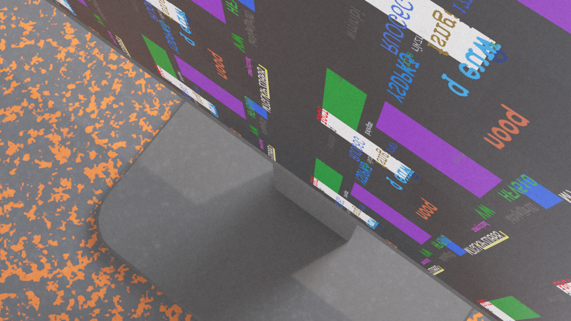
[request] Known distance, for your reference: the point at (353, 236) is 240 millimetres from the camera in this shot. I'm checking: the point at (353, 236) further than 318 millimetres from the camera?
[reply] no
